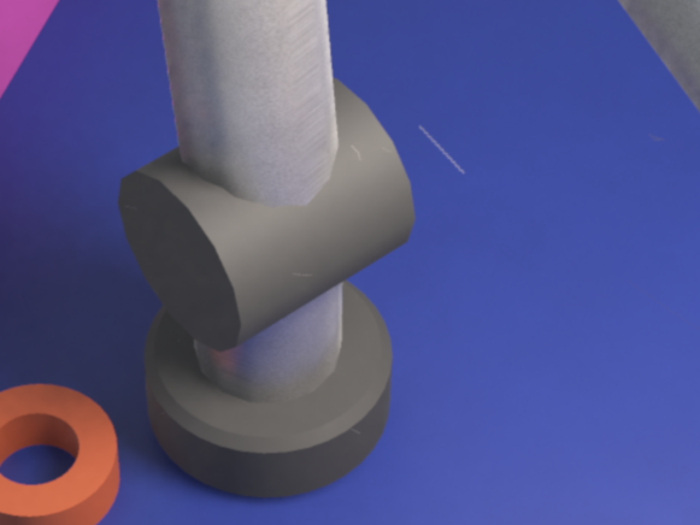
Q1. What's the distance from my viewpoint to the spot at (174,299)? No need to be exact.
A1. about 33 inches

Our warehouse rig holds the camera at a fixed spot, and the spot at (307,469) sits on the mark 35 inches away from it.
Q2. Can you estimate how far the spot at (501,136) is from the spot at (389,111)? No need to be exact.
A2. about 2 inches

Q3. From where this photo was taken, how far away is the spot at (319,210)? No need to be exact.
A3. about 32 inches

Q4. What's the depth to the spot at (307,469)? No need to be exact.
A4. 35 inches

